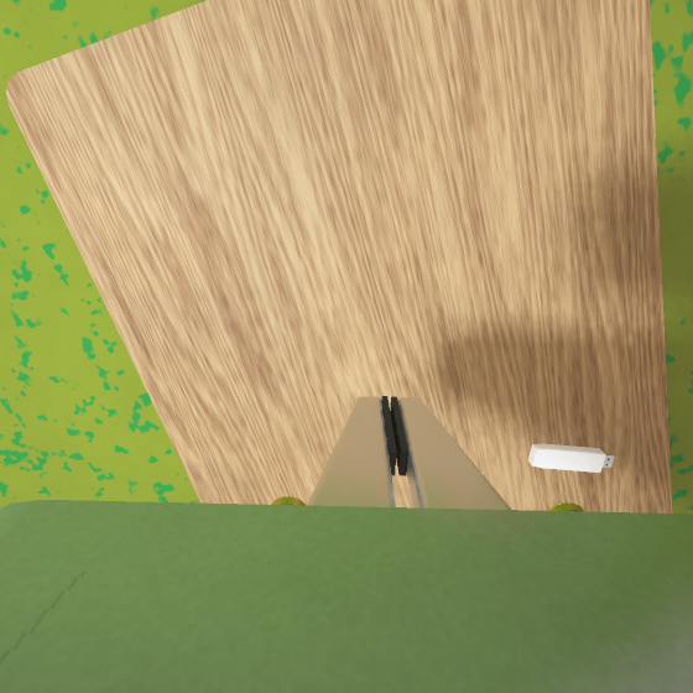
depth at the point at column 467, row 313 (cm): 22.3
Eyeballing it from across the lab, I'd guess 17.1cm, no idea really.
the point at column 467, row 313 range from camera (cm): 22.3
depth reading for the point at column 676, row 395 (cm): 23.6
